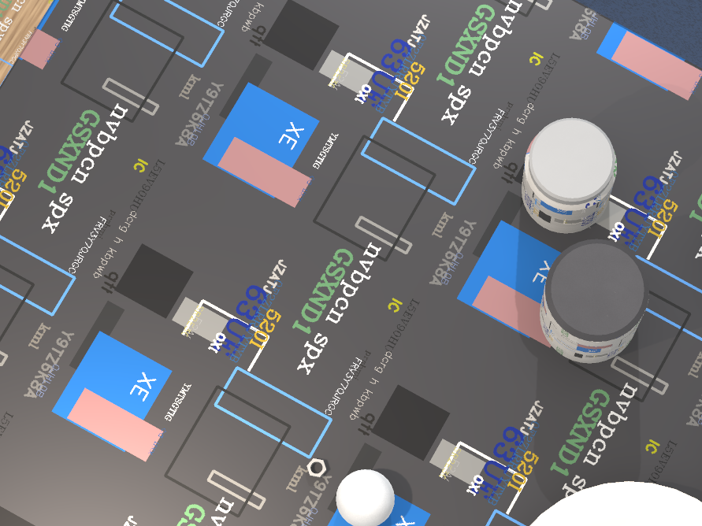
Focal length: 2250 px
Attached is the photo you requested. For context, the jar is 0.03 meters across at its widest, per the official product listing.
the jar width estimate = 0.03 meters.
